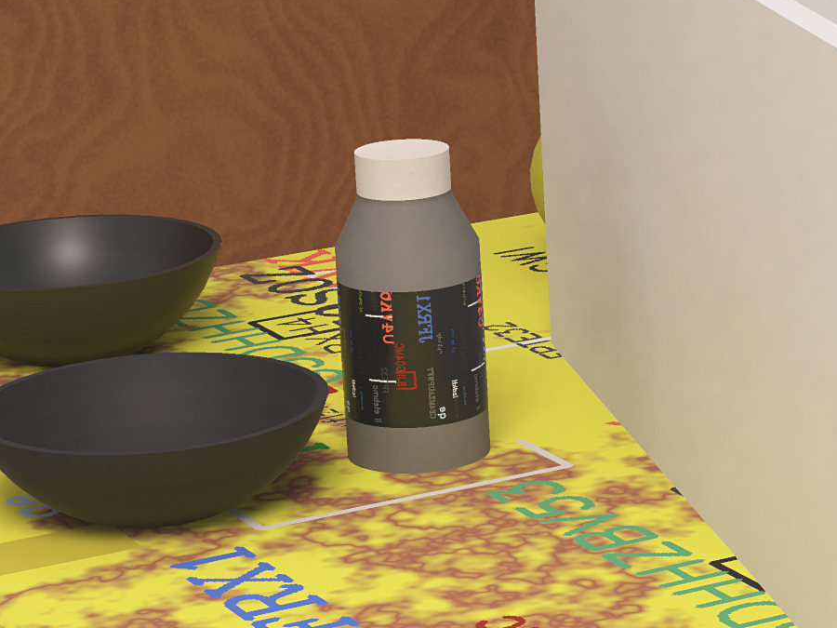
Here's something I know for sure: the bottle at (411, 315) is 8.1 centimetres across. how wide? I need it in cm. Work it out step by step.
True size = 8.1 cm (given)
No estimate is needed, so the answer is 8.1 cm.
